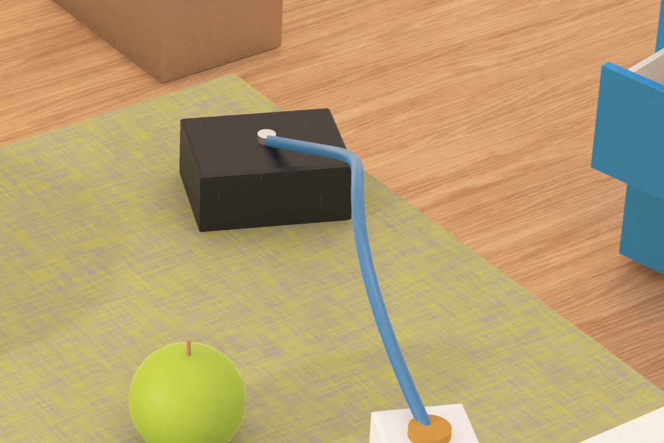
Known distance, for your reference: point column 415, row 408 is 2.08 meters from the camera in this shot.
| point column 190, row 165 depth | 2.59 meters |
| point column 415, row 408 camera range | 2.08 meters |
